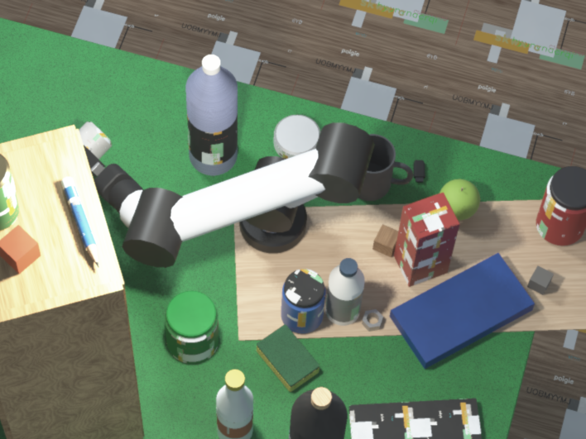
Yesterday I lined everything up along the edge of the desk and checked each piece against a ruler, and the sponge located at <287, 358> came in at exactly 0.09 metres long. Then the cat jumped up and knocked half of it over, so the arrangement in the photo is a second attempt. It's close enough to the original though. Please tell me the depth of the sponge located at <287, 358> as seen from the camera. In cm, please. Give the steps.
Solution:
Real size = 9.0 cm (as stated)
Endpoints: (269, 335), (306, 380)
Size in pixels = sqrt((306 - 269)^2 + (380 - 335)^2) = 58 px
Focal length: about 1750 px
Distance from the camera = focal length * real size / size in pixels = 1750 * 9.0 / 58 = 271.6 cm
